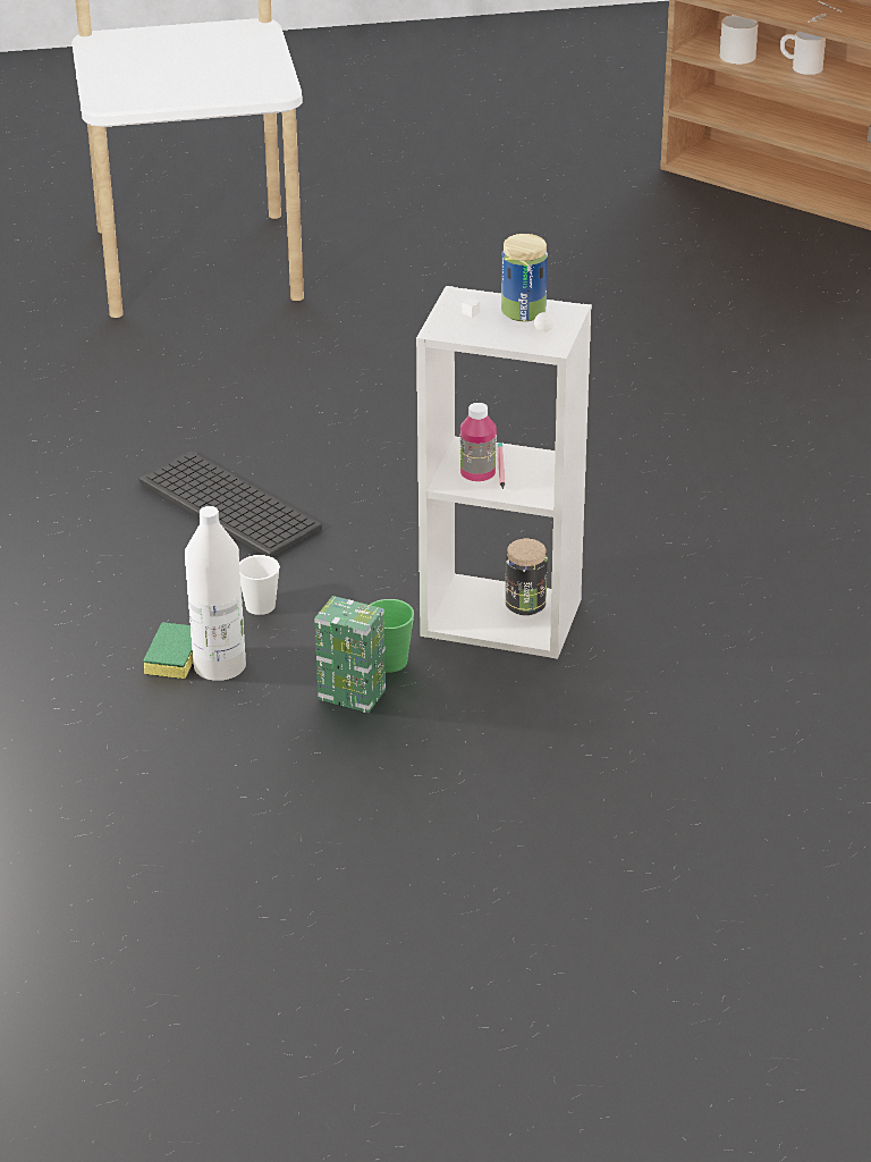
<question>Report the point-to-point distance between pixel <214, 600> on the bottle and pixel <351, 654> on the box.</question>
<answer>approximately 0.24 metres</answer>
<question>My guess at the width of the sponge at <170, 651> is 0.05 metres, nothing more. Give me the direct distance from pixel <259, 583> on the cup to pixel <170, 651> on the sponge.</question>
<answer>approximately 0.2 metres</answer>
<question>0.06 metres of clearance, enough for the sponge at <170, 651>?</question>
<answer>no</answer>
